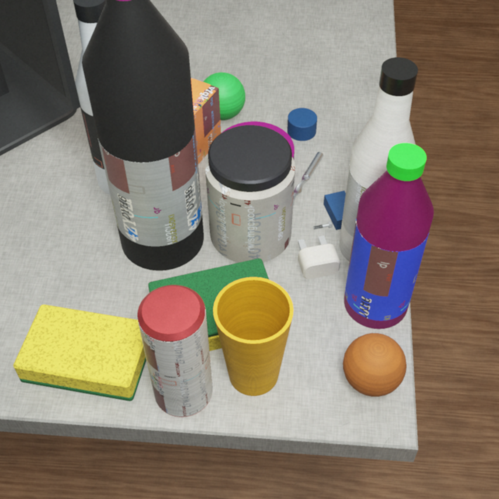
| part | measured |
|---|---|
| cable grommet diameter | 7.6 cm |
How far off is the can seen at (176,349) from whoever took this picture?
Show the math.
Actual span ≈ 5.1 cm
Edges: (145, 357), (208, 344)
Span in pixels = √((208 - 145)² + (357 - 344)²) = 64 px
Focal length ≈ 750 px
Distance from the camera = focal length × actual span / span in pixels = 750 × 5.1 / 64 = 59.8 cm
